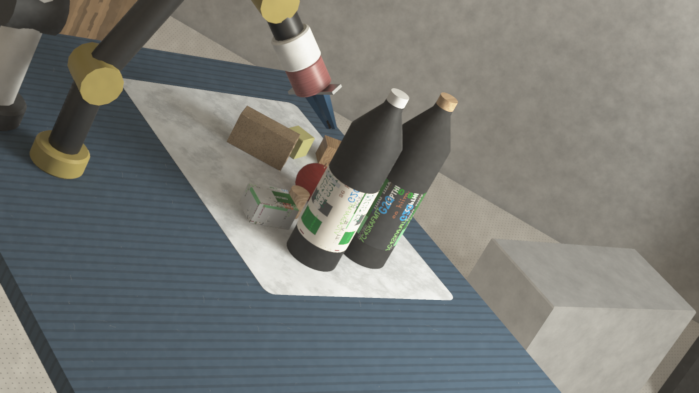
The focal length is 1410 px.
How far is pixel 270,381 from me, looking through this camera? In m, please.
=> about 1.91 m
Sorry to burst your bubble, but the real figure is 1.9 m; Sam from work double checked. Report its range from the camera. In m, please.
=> 1.9 m
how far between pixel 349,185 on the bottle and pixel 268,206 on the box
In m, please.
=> about 0.16 m
